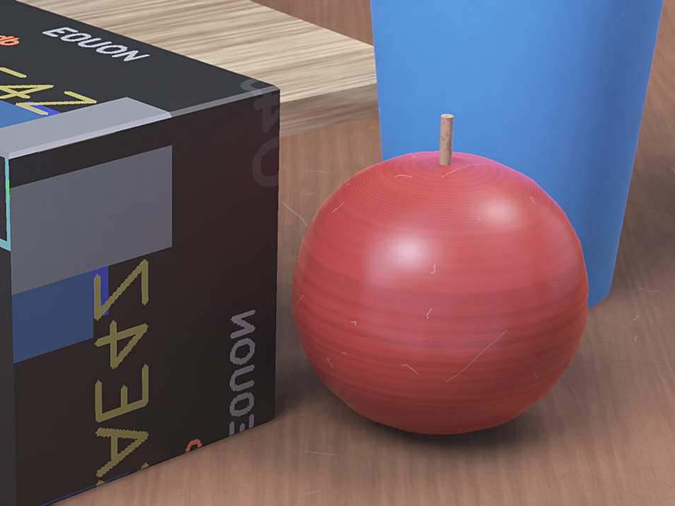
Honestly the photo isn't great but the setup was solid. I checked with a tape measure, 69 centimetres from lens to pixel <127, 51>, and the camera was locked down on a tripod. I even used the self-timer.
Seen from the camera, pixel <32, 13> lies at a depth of 72.5 centimetres.
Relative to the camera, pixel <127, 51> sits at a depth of 69 centimetres.
